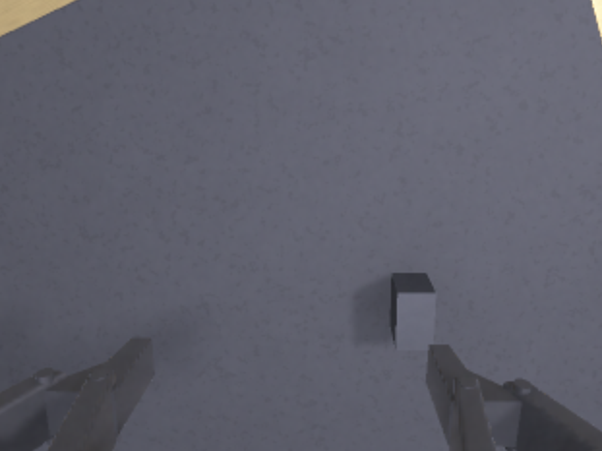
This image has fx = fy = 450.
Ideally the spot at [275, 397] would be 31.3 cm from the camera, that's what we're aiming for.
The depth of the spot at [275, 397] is 32.6 cm.
